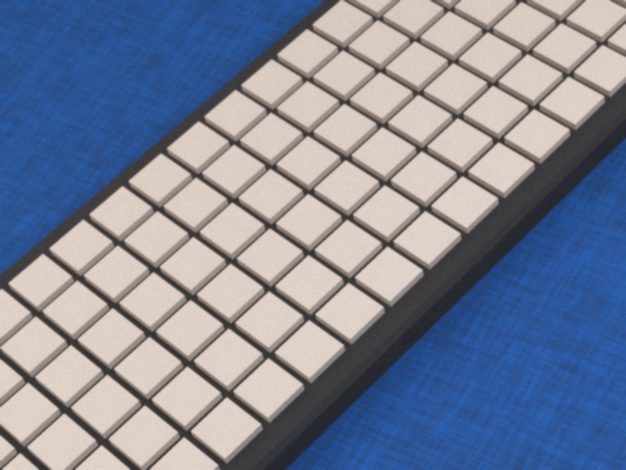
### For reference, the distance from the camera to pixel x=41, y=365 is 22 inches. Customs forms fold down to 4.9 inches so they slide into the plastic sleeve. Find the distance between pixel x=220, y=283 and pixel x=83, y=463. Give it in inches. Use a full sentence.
From pixel x=220, y=283 to pixel x=83, y=463 it is 3 inches.

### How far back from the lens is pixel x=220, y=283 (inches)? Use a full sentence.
In camera coordinates, pixel x=220, y=283 has a depth of 22 inches.

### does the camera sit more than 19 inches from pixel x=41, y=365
Yes.

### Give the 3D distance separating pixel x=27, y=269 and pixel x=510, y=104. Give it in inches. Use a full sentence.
The distance from pixel x=27, y=269 to pixel x=510, y=104 is 7 inches.

